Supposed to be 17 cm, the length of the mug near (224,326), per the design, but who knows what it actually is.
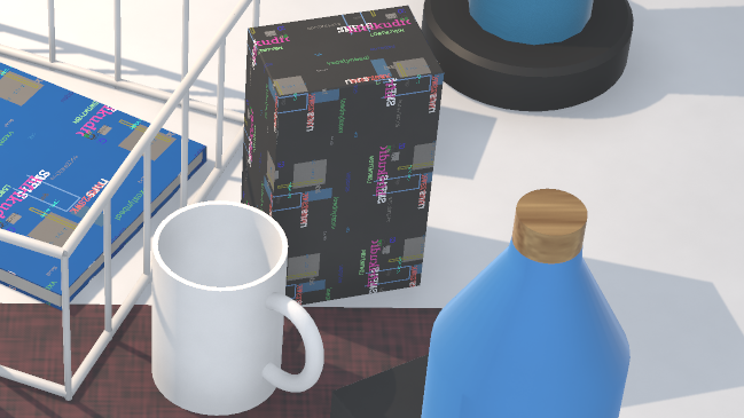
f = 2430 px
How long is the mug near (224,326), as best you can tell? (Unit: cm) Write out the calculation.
Distance from the camera: about 135.8 cm
Opposite edges: (185, 206), (253, 407)
Size in pixels = sqrt((253 - 185)^2 + (407 - 206)^2) = 212 px
Actual size = distance from the camera * size in pixels / focal length = 135.8 * 212 / 2430 = 11.8 cm
